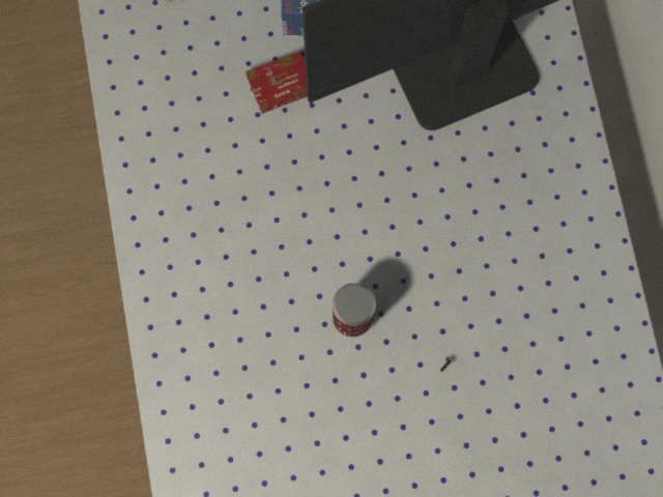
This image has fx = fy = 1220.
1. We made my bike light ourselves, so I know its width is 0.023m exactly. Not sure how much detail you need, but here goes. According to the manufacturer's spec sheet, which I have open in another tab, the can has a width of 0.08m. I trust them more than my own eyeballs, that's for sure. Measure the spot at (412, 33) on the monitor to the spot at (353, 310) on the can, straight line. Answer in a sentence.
I get 0.52m.
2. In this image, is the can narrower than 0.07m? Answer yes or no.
no
